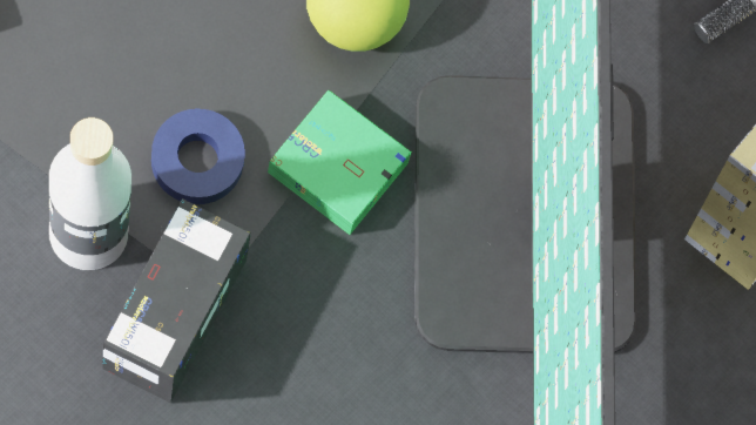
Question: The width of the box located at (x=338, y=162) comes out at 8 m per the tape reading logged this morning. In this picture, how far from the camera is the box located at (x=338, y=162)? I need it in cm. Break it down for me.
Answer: 8 m can't be right, so I'll go by the picture.
Real size ≈ 8.2 cm
Edge pixels: (296, 129), (381, 194)
Apparent size = √((381 - 296)² + (194 - 129)²) = 107 px
Focal length ≈ 3850 px
Depth = focal length × real size / apparent size = 3850 × 8.2 / 107 = 295.0 cm
